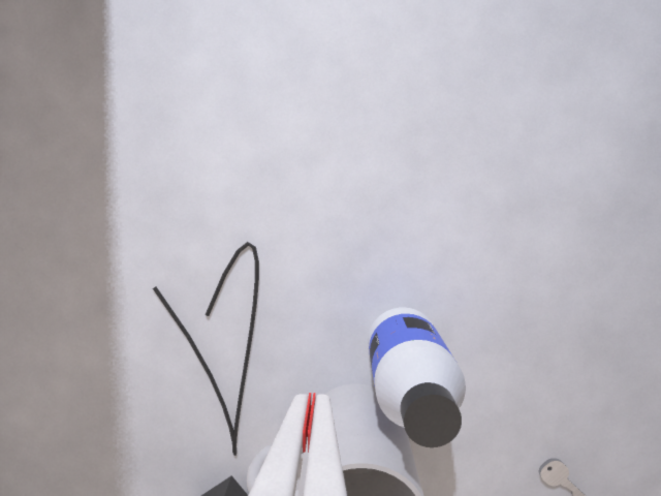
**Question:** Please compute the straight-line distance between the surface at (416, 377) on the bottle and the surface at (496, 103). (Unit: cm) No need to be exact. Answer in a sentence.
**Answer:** It's about 20 cm.

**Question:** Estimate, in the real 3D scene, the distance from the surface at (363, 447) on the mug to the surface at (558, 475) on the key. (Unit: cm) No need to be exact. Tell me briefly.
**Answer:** Somewhere around 19 cm.

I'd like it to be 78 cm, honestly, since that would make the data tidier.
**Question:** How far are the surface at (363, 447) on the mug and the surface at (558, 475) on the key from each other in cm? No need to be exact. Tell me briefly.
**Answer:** Just about 19 cm.

